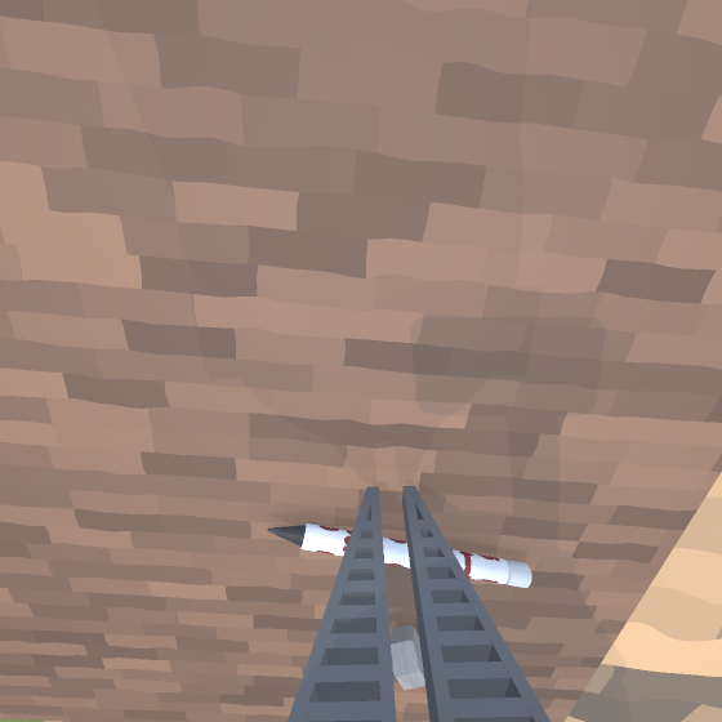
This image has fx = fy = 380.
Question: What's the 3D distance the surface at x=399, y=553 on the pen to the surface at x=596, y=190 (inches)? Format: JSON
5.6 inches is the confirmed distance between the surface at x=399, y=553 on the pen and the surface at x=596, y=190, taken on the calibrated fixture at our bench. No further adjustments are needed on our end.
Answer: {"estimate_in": 5.6}

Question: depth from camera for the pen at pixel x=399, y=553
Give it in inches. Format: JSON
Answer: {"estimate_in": 6.1}

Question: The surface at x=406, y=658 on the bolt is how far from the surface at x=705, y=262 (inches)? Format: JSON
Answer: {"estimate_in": 7.5}

